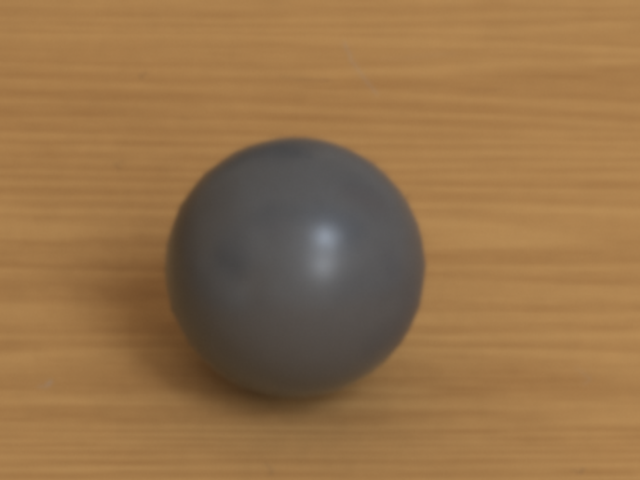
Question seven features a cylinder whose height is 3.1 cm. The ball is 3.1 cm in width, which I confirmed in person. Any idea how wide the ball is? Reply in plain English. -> 3.1 cm
